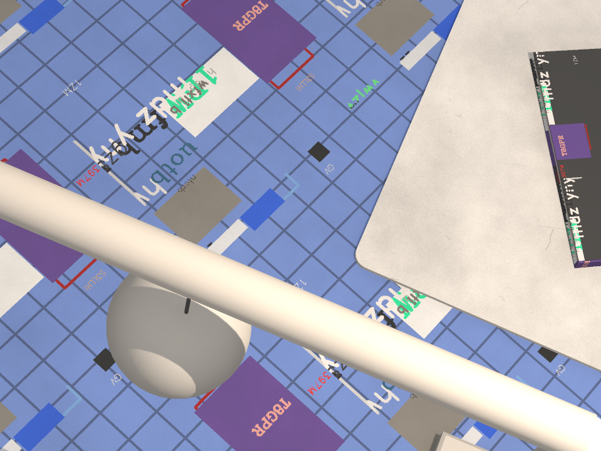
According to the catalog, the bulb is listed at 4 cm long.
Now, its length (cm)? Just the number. 4
